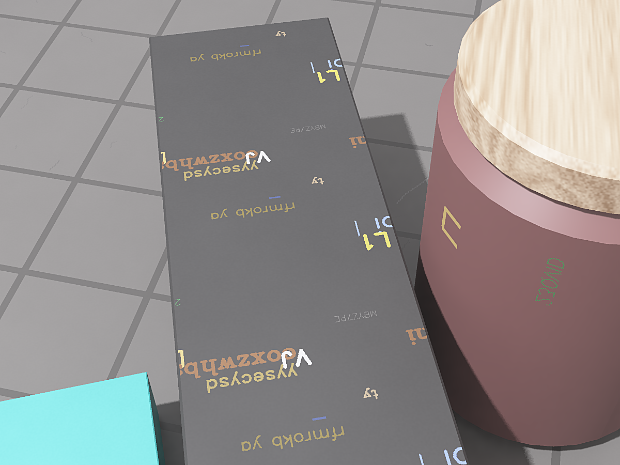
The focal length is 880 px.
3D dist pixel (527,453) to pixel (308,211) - 4.4 inches.
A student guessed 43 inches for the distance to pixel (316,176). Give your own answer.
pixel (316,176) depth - 11.1 inches.
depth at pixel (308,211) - 10.7 inches.
